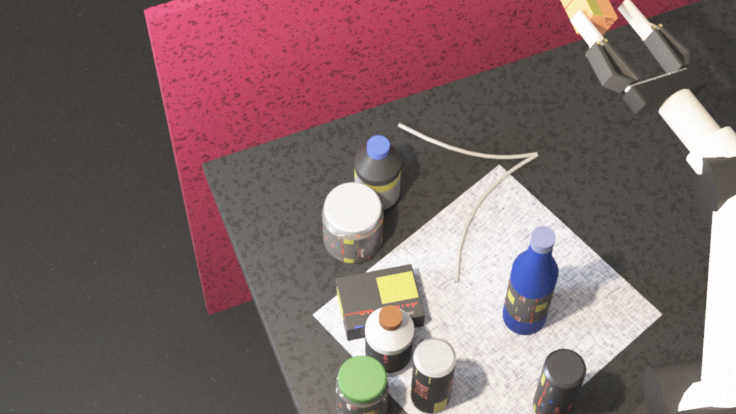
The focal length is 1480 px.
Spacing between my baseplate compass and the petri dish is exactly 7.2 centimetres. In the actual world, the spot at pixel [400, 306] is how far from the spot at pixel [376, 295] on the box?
3 centimetres.
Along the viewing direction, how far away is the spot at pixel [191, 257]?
304 centimetres.
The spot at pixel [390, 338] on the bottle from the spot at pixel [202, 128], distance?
66 centimetres.
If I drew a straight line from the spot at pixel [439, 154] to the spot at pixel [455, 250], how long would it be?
16 centimetres.
